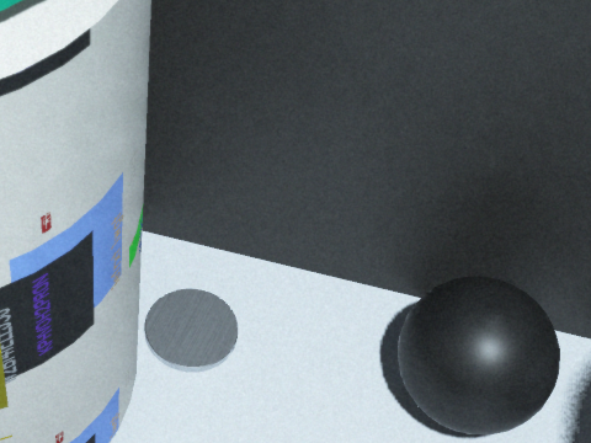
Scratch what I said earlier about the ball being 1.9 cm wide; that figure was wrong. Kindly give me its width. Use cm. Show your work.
Distance from the camera ≈ 22.4 cm
Endpoints: (398, 355), (559, 355)
Size in the image = 559 − 398 = 161 px
Focal length ≈ 1190 px
Real size = distance from the camera × size in the image / focal length = 22.4 × 161 / 1190 = 3.0 cm
